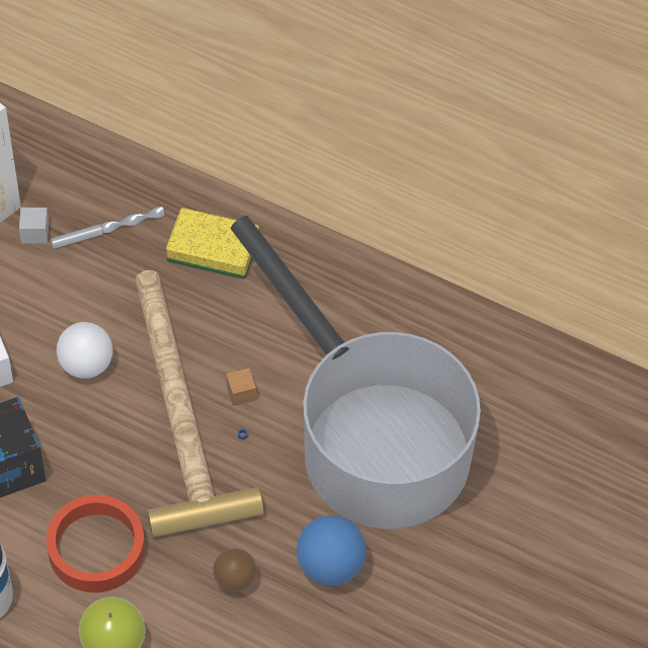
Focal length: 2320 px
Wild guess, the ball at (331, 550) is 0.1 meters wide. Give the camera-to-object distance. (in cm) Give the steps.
True size ≈ 6.5 cm
Edge pixels: (297, 550), (366, 550)
Apparent size = 366 - 297 = 69 px
Distance = focal length * true size / apparent size = 2320 * 6.5 / 69 = 218.6 cm
